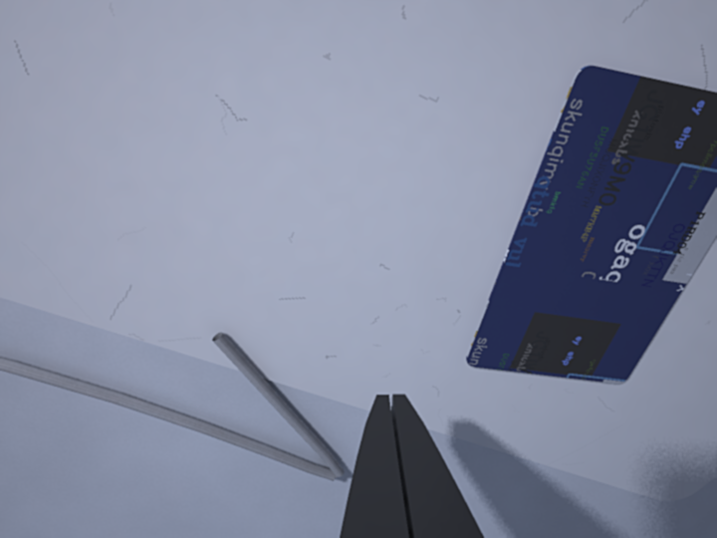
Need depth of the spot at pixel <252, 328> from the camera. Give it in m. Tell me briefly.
The spot at pixel <252, 328> sits 0.131 meters from the camera.

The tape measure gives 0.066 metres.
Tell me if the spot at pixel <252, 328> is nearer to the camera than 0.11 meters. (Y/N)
Y.

